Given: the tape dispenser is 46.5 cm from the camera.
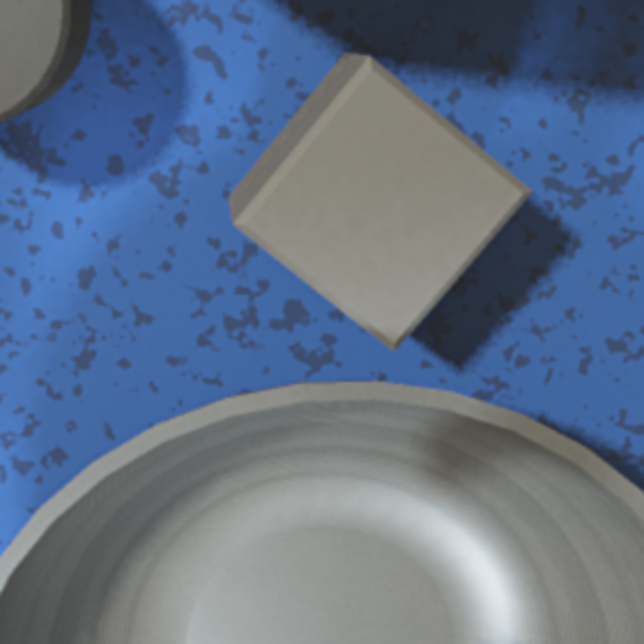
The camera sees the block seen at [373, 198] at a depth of 17.3 cm.
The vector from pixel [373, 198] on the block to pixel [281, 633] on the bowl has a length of 9.7 cm.
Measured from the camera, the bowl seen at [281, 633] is 22.4 cm away.
